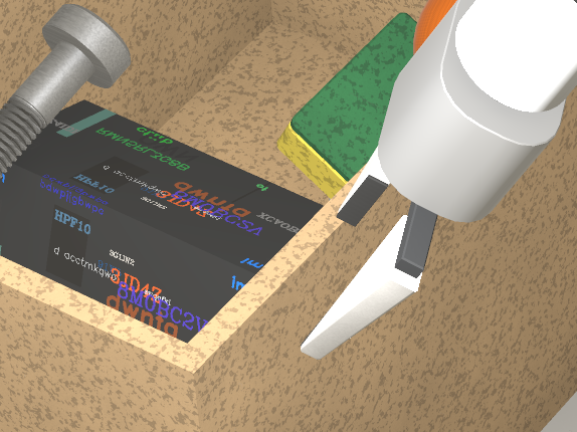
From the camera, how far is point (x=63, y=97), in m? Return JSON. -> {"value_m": 1.8}
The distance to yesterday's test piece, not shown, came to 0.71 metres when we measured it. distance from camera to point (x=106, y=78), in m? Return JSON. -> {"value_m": 1.8}
